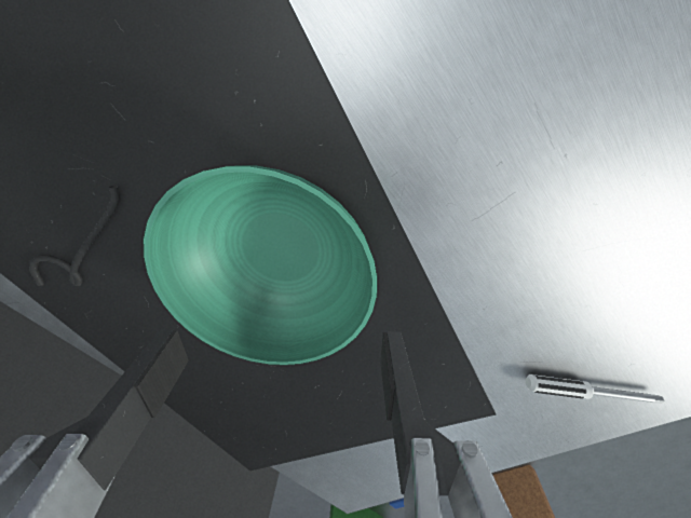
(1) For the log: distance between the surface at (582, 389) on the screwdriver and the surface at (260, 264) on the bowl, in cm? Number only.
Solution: 32.9
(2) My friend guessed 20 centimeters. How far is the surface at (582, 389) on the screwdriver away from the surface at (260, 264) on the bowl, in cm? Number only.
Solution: 32.9
